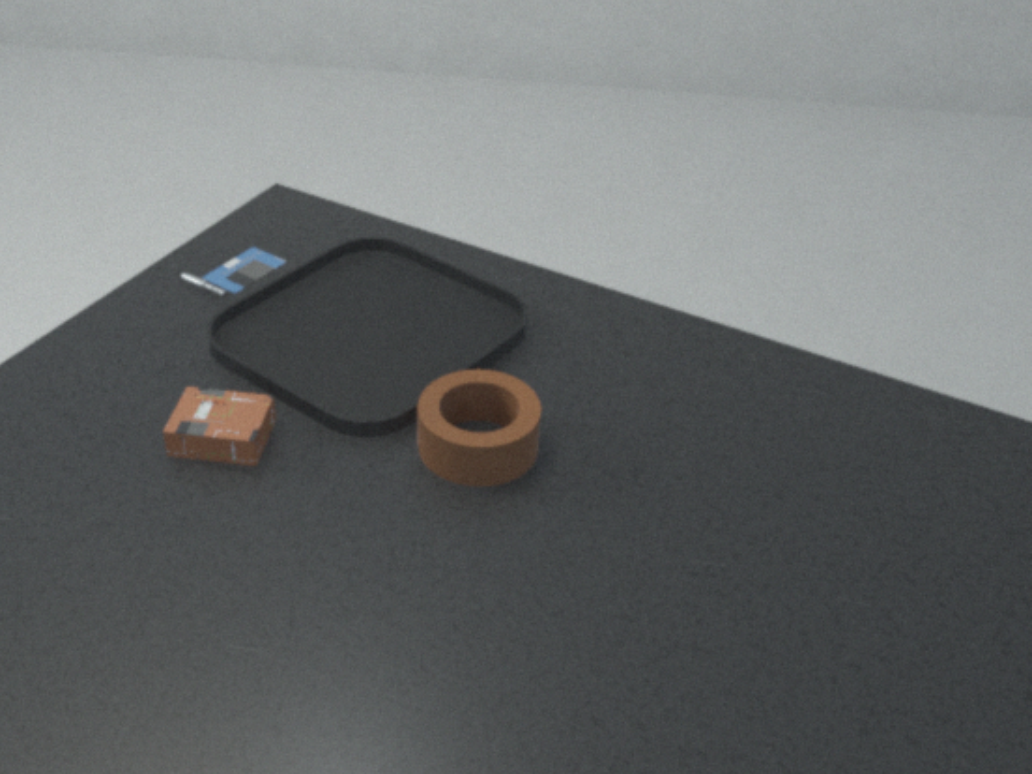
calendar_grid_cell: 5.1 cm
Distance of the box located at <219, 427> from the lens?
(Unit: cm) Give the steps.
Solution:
True size ≈ 9.5 cm
Edges: (170, 420), (270, 431)
Size in the image = √((270 - 170)² + (431 - 420)²) = 101 px
Focal length ≈ 1180 px
Distance from the camera = focal length · true size / size in the image = 1180 · 9.5 / 101 = 111.0 cm
